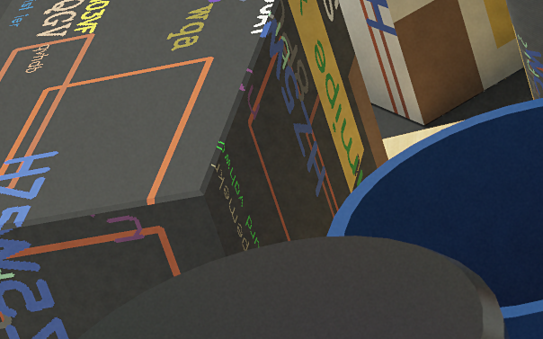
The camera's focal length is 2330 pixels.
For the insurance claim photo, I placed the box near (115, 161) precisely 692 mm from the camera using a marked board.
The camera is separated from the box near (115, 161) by 692 mm.
